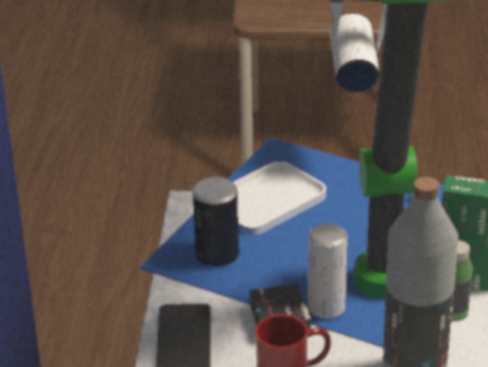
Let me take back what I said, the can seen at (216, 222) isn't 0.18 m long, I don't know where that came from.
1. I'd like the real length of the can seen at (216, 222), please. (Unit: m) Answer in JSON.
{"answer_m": 0.13}
